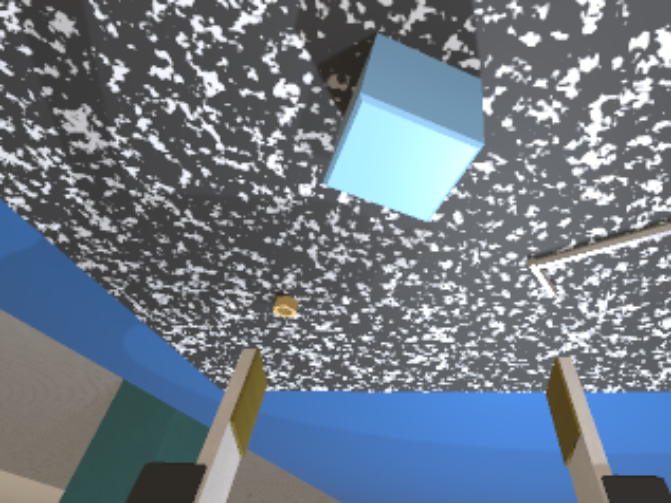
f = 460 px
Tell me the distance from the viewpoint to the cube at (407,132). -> Depth: 5 inches.
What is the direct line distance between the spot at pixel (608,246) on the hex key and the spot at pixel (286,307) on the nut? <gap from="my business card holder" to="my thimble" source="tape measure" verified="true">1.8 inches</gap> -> approx 7 inches
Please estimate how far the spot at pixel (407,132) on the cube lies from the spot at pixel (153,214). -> About 6 inches.
